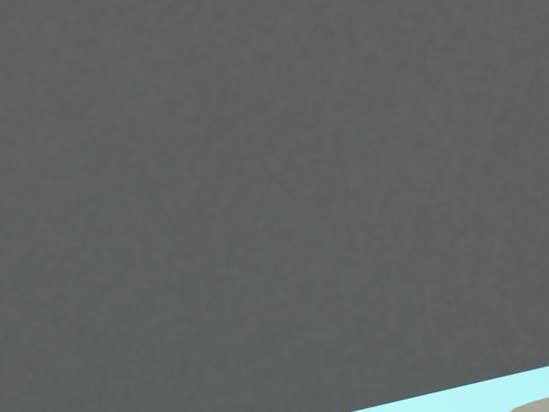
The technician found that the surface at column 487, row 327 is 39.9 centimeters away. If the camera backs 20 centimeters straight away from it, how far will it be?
59.9 centimeters
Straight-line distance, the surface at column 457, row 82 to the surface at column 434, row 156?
1.8 centimeters
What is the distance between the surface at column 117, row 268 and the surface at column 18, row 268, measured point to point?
2.2 centimeters
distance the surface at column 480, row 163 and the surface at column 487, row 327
4.4 centimeters
